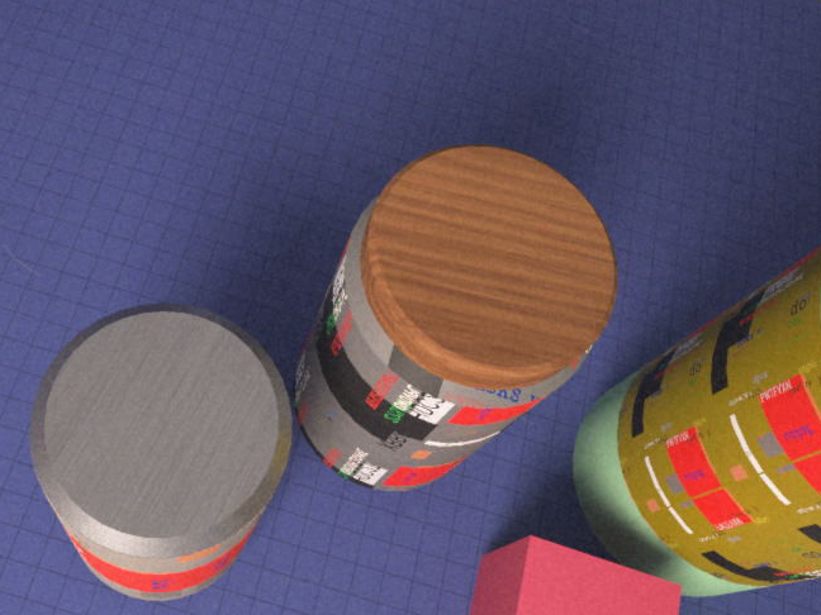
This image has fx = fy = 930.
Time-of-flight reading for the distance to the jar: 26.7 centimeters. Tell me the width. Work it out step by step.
Distance: about 26.7 cm (from the question)
Edges: (342, 255), (554, 390)
Size in pixels = sqrt((554 - 342)^2 + (390 - 255)^2) = 251 px
Real size = distance * size in pixels / focal length = 26.7 * 251 / 930 = 7.2 cm
